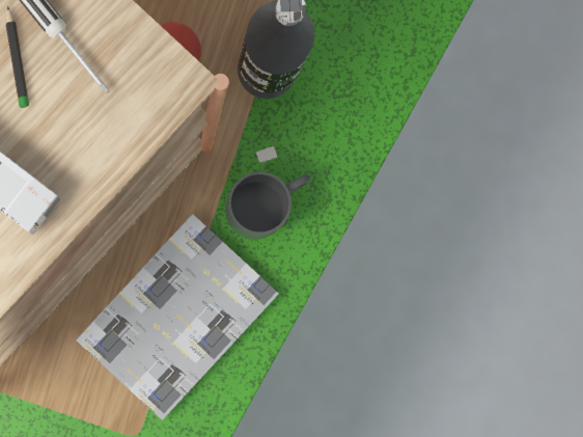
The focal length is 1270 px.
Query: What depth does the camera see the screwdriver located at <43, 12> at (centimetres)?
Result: 117.6
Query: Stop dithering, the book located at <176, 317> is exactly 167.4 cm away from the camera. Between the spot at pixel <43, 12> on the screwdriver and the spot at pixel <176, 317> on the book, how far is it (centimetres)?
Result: 54
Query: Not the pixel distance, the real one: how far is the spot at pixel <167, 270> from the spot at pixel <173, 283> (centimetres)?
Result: 2
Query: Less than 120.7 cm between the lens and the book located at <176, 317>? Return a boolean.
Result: False
